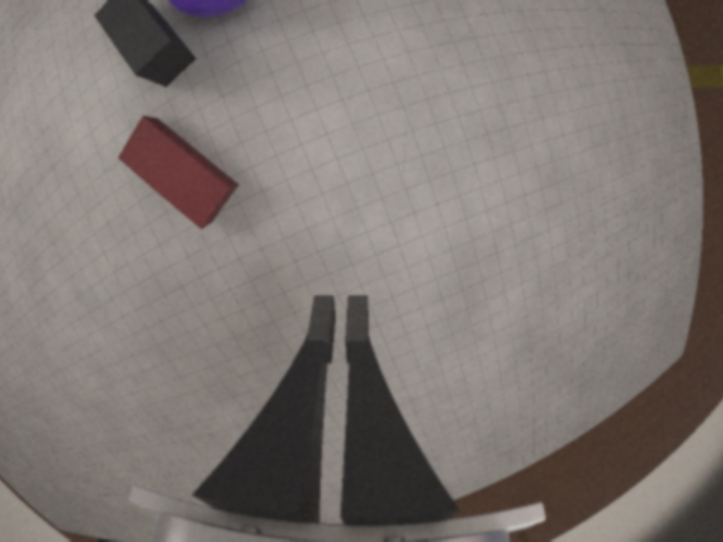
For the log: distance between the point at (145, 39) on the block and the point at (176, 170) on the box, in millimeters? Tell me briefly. My estimate is 98 mm.
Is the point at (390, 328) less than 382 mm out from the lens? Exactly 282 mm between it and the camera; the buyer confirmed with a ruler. yep
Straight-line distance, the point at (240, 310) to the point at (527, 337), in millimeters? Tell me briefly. I get 286 mm.
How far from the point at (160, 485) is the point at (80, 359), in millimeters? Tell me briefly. Straight line: 235 mm.
